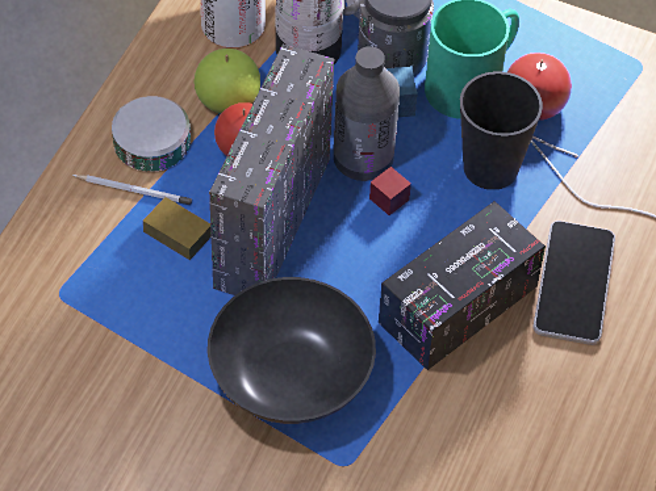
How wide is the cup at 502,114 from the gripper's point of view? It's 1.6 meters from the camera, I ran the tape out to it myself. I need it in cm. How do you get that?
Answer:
Depth = 160.0 cm (your figure)
Edges: (462, 131), (534, 131)
Apparent span = 534 - 462 = 72 px
Focal length: about 1900 px
Physical span = depth * apparent span / focal length = 160.0 * 72 / 1900 = 6.1 cm
